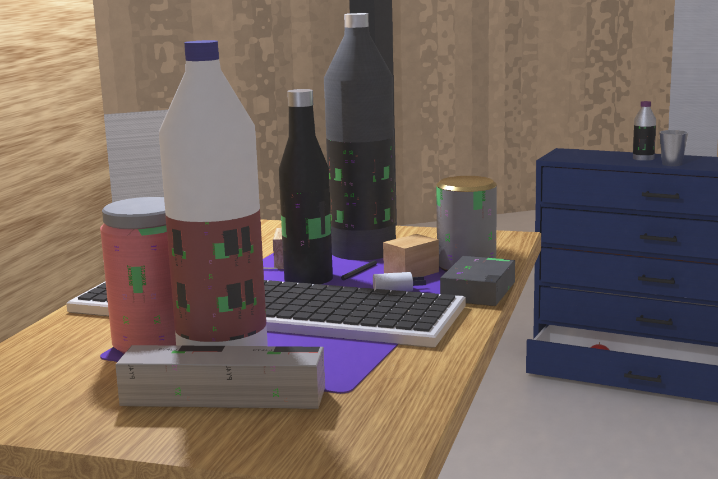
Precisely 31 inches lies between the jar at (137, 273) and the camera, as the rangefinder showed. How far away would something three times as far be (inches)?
93 inches

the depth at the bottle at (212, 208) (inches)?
About 28.5 inches

